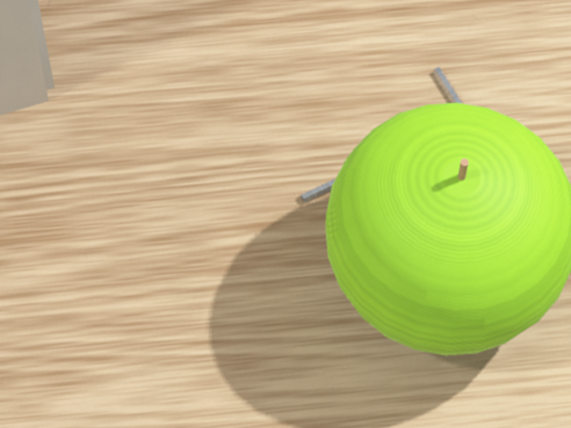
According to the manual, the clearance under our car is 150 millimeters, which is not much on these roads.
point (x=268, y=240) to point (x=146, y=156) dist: 53 millimeters
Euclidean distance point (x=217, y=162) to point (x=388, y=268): 105 millimeters
